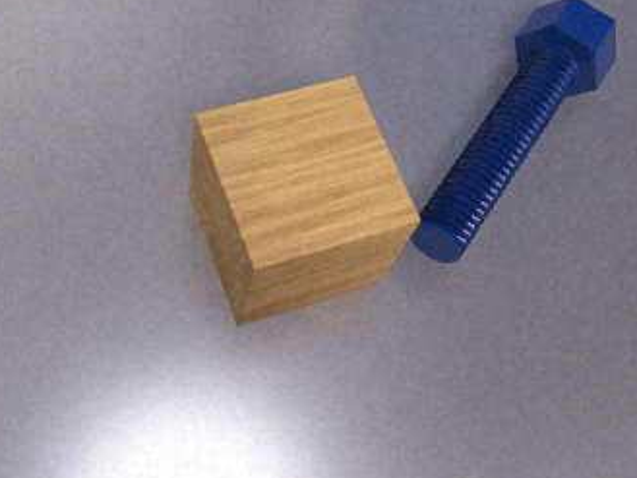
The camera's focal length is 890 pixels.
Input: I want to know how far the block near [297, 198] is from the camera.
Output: 25.3 cm
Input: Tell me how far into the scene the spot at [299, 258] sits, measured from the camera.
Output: 24.8 cm
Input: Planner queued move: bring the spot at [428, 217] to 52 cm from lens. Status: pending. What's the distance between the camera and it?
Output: 29.1 cm
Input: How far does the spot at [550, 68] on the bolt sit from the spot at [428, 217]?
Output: 7.8 cm
